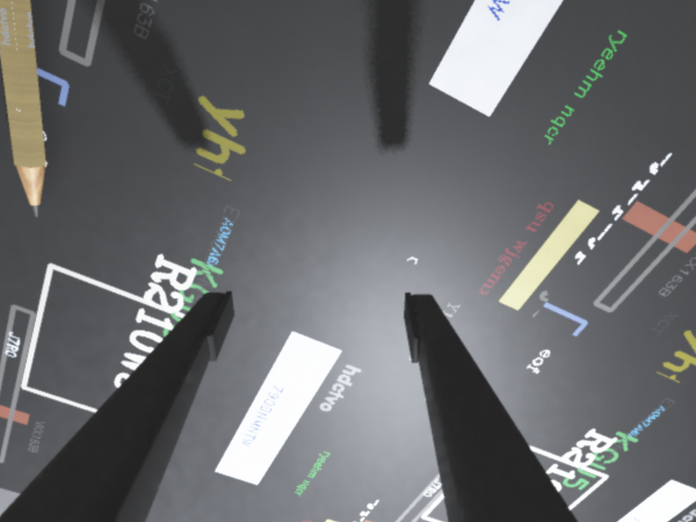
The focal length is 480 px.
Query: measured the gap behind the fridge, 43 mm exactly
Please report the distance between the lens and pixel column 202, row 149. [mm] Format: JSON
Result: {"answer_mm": 171}
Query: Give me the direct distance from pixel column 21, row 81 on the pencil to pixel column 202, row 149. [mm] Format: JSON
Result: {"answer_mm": 58}
